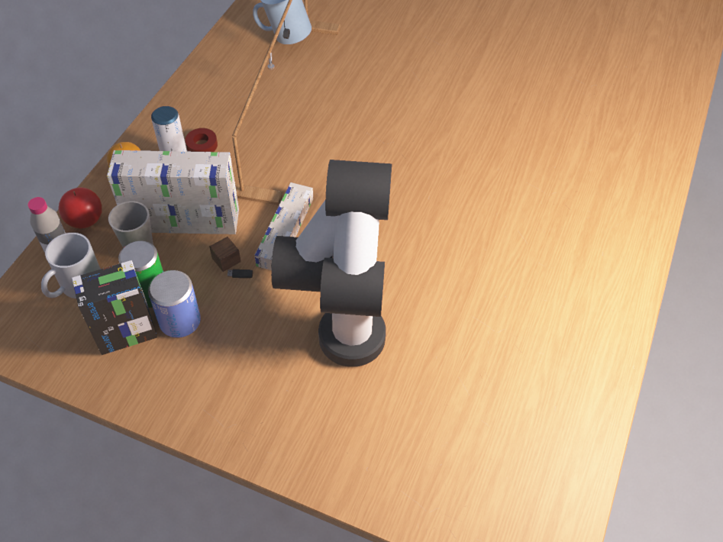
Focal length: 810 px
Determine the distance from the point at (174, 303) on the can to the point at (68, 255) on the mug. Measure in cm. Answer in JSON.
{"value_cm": 28}
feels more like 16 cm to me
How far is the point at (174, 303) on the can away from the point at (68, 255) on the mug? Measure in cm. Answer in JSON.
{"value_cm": 28}
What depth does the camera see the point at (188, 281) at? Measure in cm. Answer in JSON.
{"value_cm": 138}
